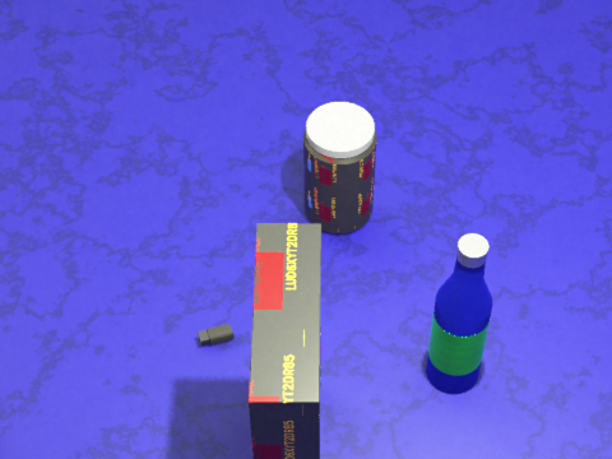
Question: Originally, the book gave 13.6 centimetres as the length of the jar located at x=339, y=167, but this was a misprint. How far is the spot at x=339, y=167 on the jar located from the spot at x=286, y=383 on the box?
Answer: Approx. 42.7 centimetres

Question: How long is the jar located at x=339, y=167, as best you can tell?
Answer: Approx. 16.2 centimetres

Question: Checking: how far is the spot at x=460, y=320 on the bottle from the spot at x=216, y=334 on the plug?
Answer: Approx. 29.9 centimetres

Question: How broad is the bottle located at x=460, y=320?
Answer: Approx. 5.8 centimetres

